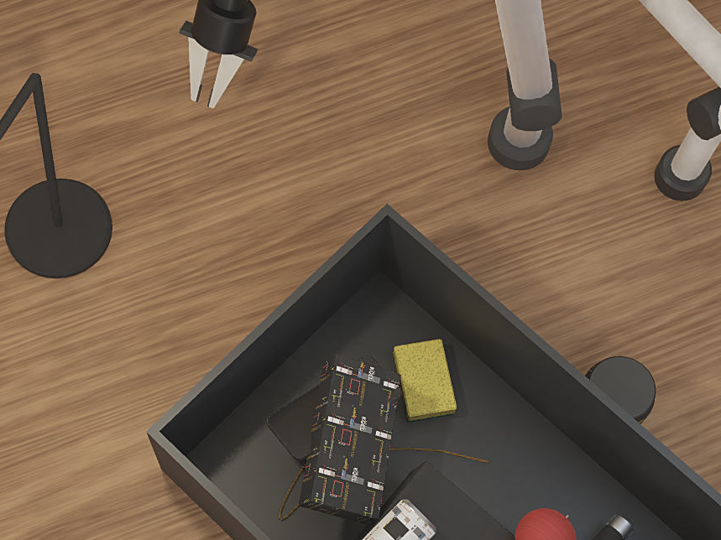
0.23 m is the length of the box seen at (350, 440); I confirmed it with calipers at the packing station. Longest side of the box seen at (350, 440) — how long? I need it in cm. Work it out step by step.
True size = 23.0 cm (as stated)
There's nothing to calculate: the length is 23.0 cm.
